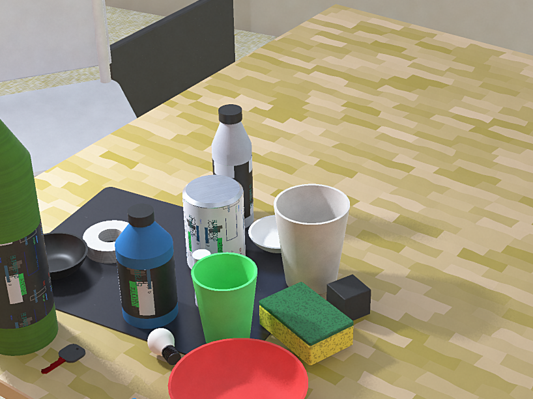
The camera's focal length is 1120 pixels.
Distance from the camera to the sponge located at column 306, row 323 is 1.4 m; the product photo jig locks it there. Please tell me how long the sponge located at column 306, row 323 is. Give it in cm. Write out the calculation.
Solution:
Depth ≈ 140.0 cm (your figure)
Opposite edges: (272, 294), (339, 350)
Apparent size = √((339 − 272)² + (350 − 294)²) = 87 px
True size = depth × apparent size / focal length = 140.0 × 87 / 1120 = 10.9 cm
